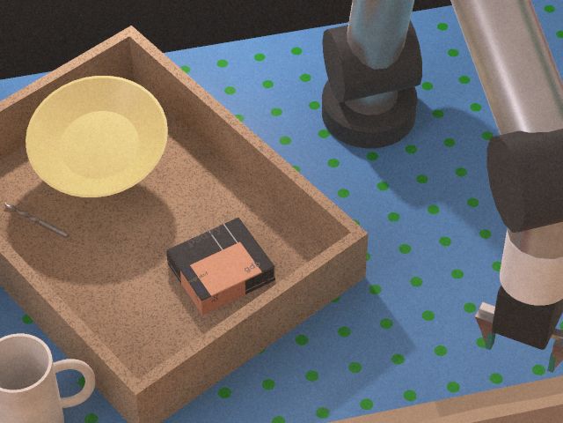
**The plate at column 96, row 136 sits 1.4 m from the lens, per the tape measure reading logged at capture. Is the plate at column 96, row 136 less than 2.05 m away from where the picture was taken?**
yes

